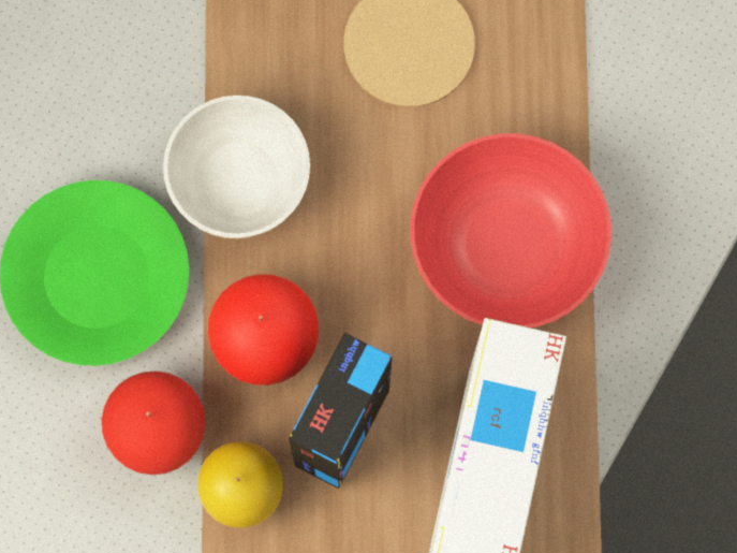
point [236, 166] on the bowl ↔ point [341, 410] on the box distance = 0.9 feet
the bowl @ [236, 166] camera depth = 5.5 feet
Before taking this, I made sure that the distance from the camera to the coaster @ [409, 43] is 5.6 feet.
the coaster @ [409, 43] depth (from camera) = 5.6 feet
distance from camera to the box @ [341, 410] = 4.9 feet
